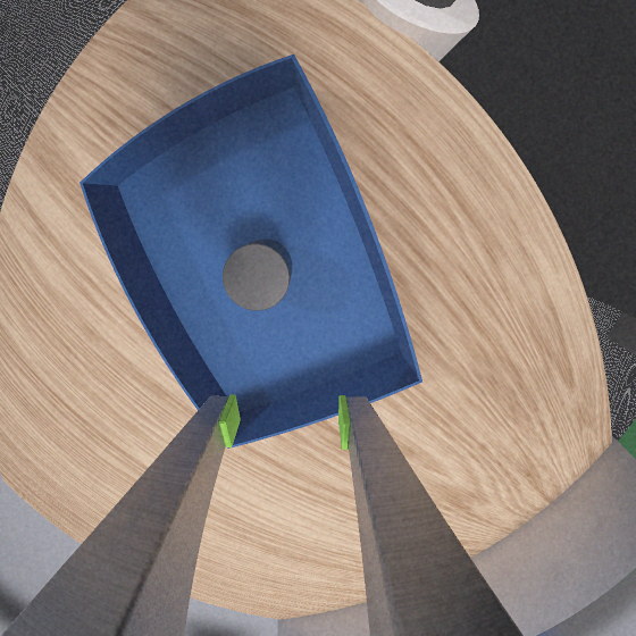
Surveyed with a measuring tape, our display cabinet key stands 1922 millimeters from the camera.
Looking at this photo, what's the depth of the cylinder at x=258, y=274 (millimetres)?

Somewhere near 146 millimeters.

